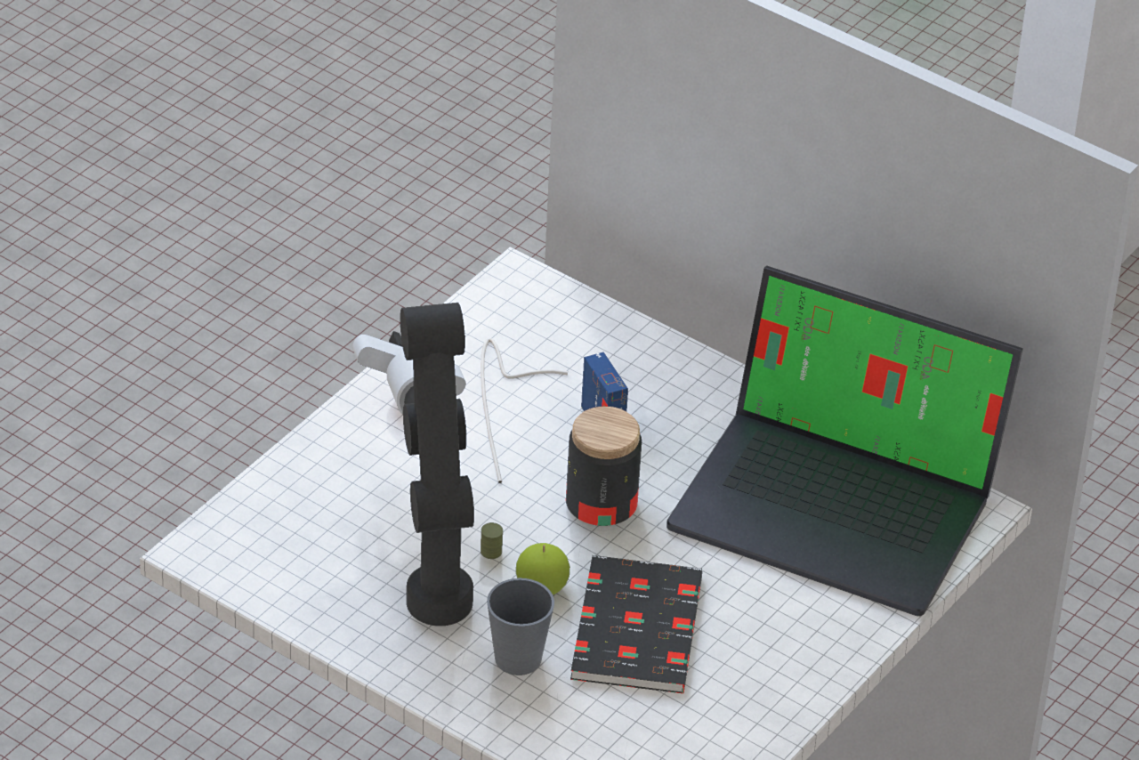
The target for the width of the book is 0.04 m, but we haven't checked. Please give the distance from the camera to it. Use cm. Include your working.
Real span ≈ 13.4 cm
Endpoints: (581, 615), (692, 632)
Span in pixels = √((692 − 581)² + (632 − 615)²) = 112 px
Focal length ≈ 3980 px
Depth = focal length × real span / span in pixels = 3980 × 13.4 / 112 = 476.2 cm
